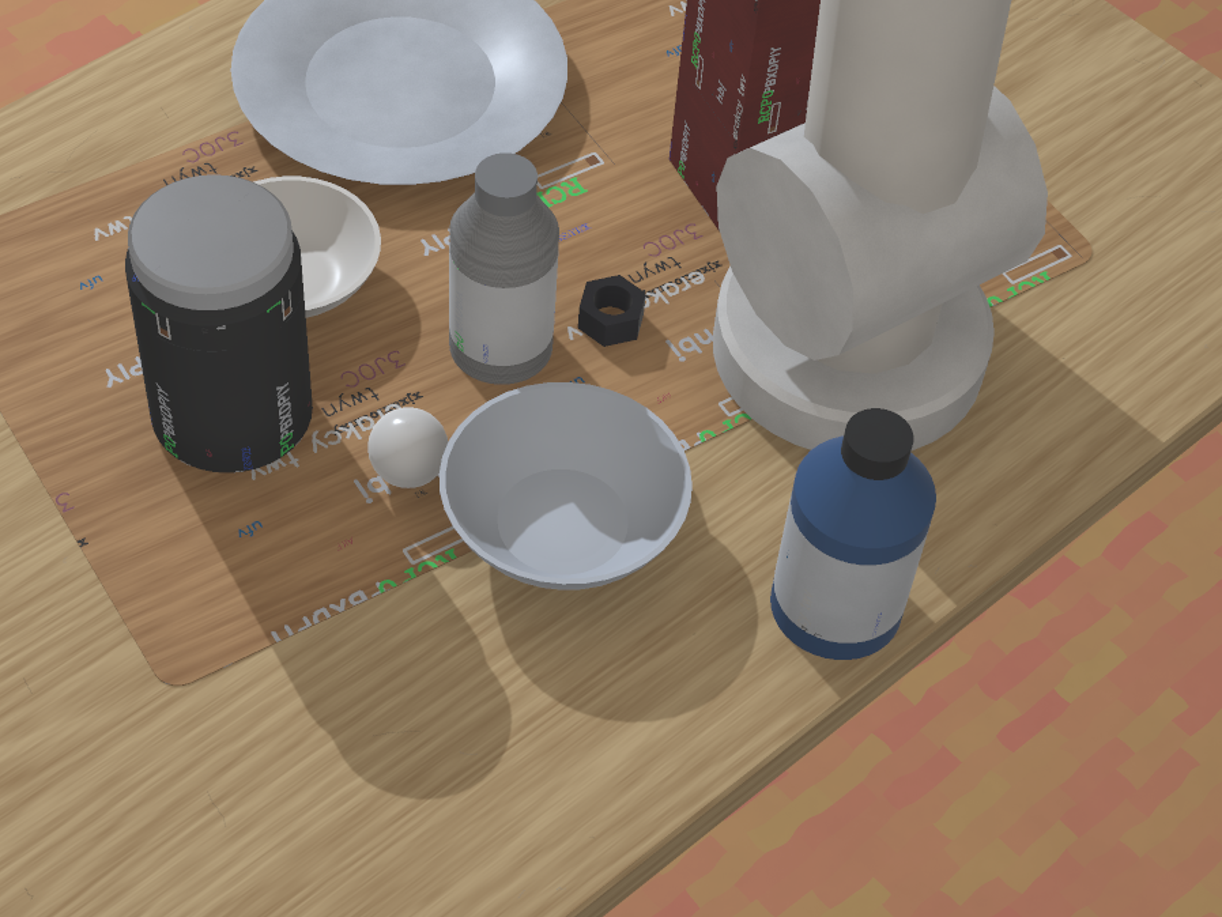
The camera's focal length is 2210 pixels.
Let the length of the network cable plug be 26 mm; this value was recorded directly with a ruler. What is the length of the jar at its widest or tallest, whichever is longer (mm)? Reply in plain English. Somewhere around 149 mm.
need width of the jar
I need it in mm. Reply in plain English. 78 mm or so.
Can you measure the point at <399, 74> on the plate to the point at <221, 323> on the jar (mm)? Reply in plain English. Around 319 mm, point to point.
